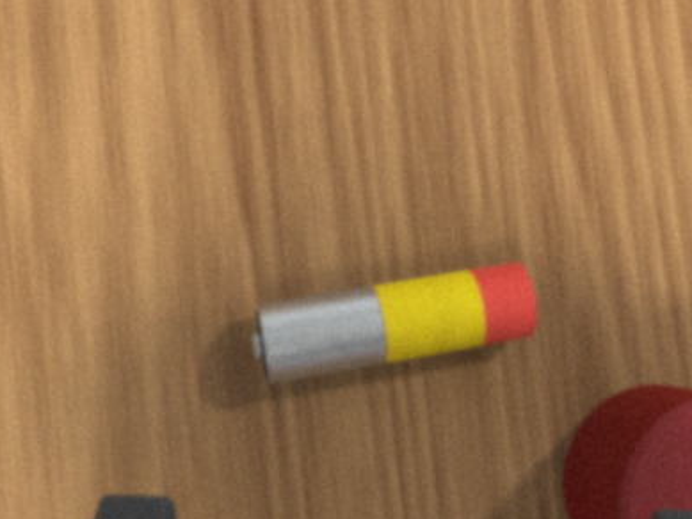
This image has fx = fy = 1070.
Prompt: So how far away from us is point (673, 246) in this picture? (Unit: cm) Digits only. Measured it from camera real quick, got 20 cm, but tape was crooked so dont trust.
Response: 21

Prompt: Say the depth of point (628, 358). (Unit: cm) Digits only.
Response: 21

